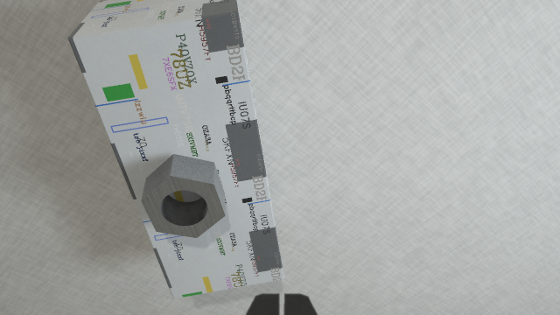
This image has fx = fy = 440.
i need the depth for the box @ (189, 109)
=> 221mm, roughly.
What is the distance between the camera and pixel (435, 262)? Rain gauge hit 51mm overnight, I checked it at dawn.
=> The camera is 410mm from pixel (435, 262).
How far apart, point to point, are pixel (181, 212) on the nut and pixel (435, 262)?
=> 269mm or so.
